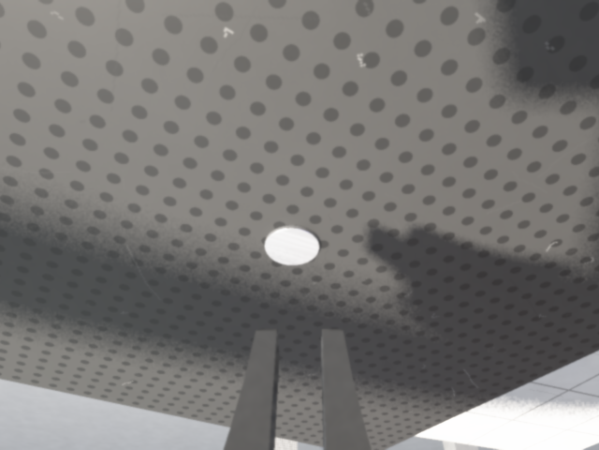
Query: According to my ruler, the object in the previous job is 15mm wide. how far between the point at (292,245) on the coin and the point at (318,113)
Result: It comes to 60mm.
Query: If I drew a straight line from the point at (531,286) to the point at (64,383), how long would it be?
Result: 276mm
